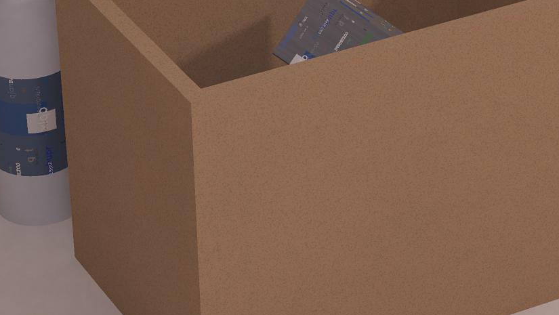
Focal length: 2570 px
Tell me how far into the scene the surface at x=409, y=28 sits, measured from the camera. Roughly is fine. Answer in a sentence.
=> Its depth is about 6 ft.
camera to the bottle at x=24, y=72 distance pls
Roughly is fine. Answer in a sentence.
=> The camera is 6 ft from the bottle at x=24, y=72.
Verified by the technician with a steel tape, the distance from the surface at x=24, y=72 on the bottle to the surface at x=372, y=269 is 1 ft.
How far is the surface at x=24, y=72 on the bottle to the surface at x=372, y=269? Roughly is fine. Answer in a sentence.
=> The answer is 1 ft.
